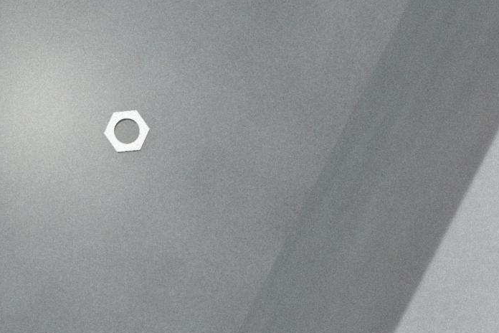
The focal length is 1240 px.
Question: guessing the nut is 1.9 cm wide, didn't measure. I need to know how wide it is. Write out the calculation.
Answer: Distance ~ 30.6 cm
Edges: (105, 133), (148, 129)
Size in pixels = sqrt((148 - 105)**2 + (133 - 129)**2) = 43 px
True size = distance * size in pixels / focal length = 30.6 * 43 / 1240 = 1.1 cm
